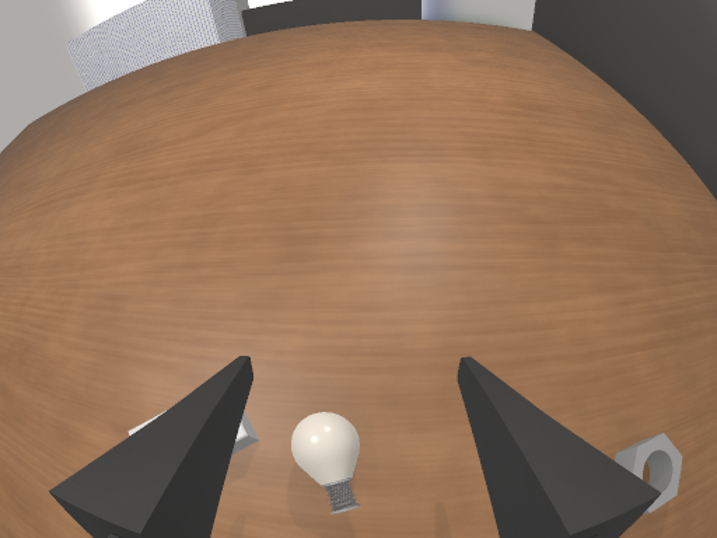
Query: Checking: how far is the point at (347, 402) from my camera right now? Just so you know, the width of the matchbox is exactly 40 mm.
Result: approx. 162 mm
